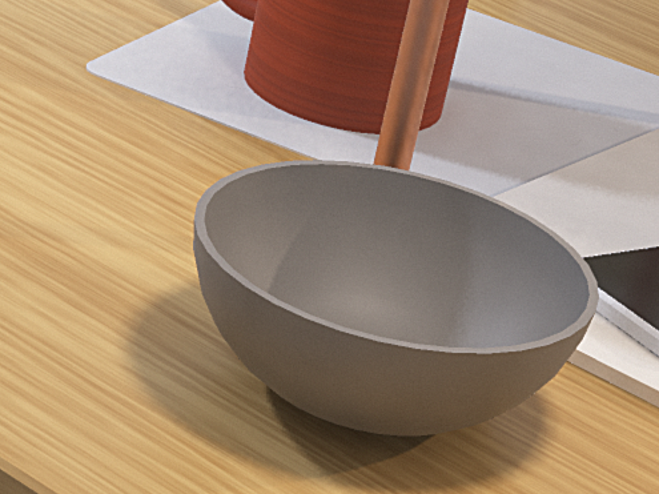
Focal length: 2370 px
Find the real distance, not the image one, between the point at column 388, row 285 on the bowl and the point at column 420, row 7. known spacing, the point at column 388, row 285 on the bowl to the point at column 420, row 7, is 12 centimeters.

12 centimeters.

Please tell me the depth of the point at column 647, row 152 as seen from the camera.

124.7 centimeters.

